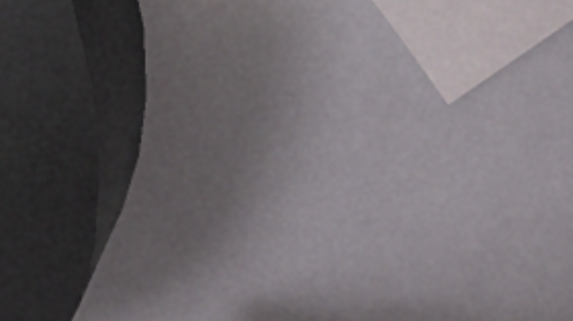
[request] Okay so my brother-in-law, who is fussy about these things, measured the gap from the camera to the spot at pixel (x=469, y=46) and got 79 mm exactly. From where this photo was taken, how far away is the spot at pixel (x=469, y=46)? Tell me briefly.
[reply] 79 mm, as you mentioned.
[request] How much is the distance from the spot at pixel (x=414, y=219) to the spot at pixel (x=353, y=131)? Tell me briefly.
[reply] I get 18 mm.
